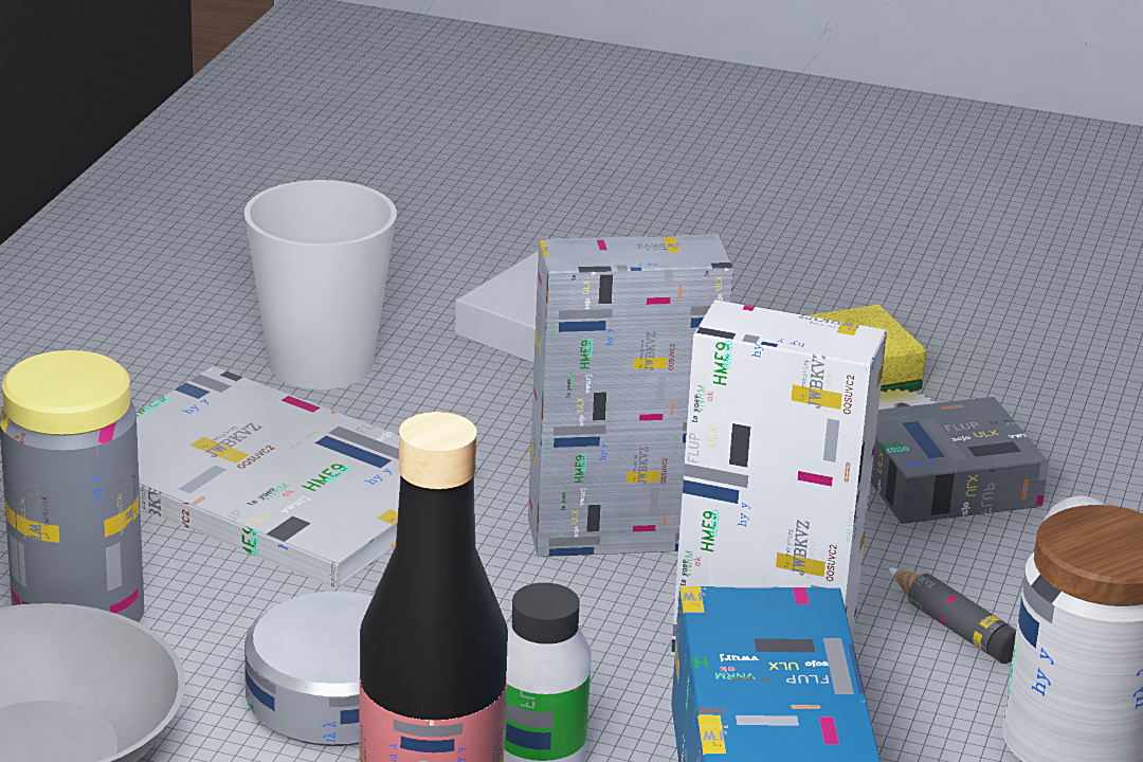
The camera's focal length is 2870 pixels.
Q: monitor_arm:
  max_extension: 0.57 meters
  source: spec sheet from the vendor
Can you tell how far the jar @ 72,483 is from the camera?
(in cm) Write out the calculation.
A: Real size ≈ 6.3 cm
Edge pixels: (5, 490), (139, 484)
Size in the image = √((139 - 5)² + (490 - 484)²) = 134 px
Depth = focal length × real size / size in the image = 2870 × 6.3 / 134 = 134.9 cm
